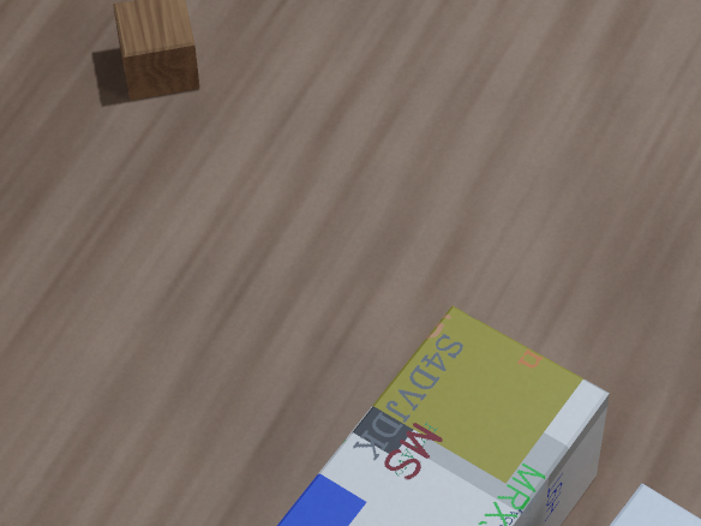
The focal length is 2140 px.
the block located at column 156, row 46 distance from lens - 590 mm
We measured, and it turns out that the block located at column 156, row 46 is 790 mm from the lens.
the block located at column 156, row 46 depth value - 790 mm
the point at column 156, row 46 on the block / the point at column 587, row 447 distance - 229 mm
